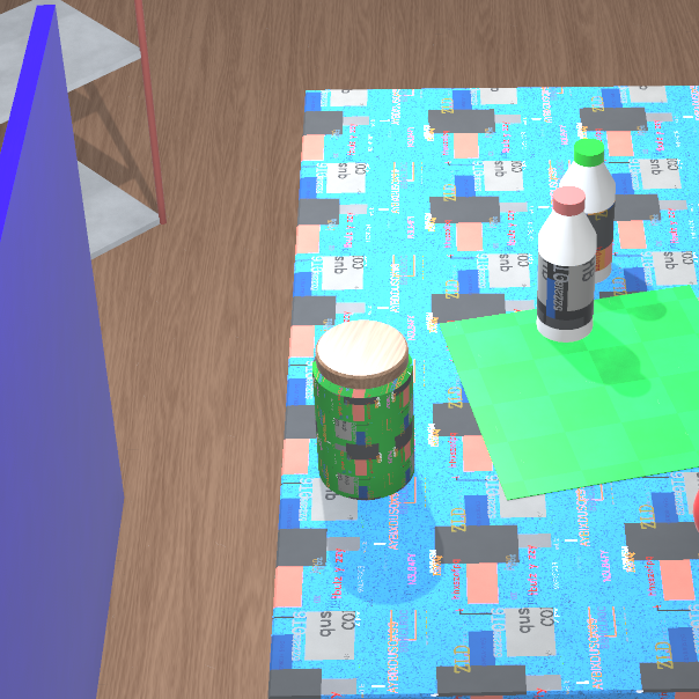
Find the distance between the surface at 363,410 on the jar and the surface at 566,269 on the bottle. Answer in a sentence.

The surface at 363,410 on the jar and the surface at 566,269 on the bottle are 29 cm apart.

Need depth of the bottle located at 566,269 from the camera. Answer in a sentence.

Along the camera's viewing axis, the bottle located at 566,269 is 207 cm out.

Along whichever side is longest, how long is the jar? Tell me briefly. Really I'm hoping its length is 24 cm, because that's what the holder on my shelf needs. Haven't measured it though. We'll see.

Along its longest axis, the jar measures 16 cm.

